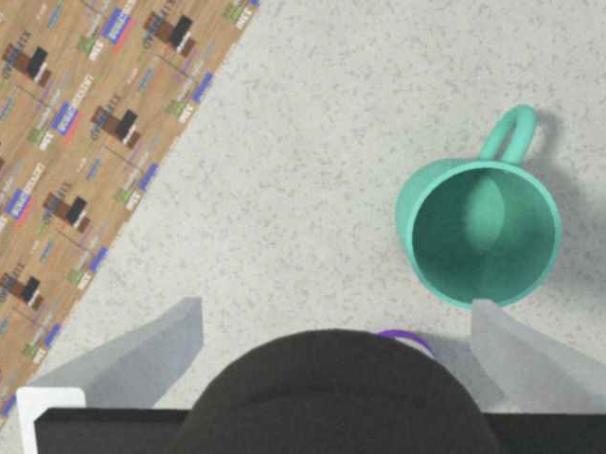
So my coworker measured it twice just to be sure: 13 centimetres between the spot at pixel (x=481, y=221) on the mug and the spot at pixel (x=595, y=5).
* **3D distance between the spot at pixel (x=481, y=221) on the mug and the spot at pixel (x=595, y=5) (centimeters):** 13
